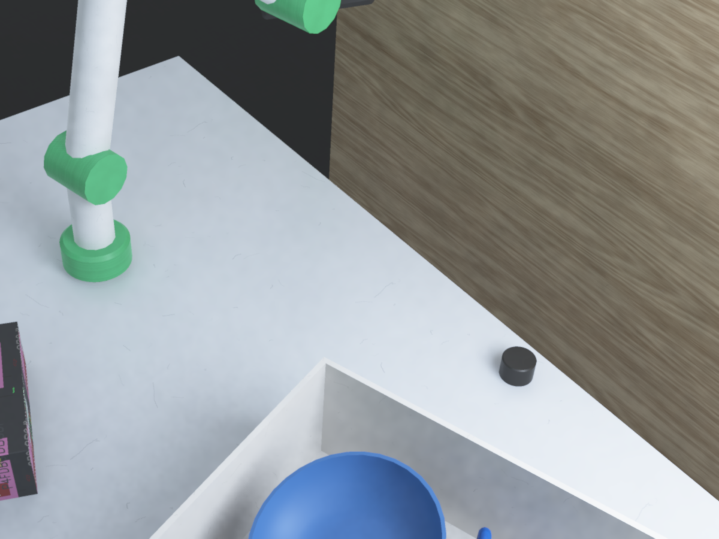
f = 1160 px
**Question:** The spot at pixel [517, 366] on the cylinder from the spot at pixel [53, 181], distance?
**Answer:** around 22.6 inches

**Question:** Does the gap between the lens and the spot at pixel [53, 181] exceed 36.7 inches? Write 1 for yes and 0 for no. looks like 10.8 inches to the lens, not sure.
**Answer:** 1

